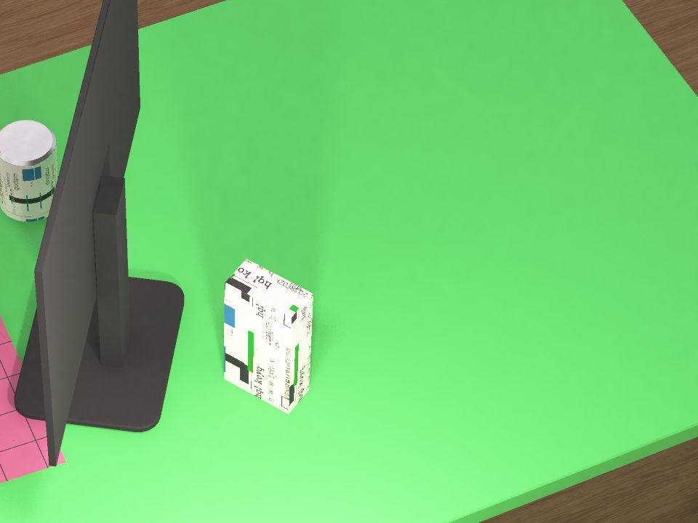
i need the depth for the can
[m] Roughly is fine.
Approx. 3.4 m
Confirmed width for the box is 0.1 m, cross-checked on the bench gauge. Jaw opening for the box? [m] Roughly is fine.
0.1 m
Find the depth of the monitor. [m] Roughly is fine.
Approx. 3.1 m
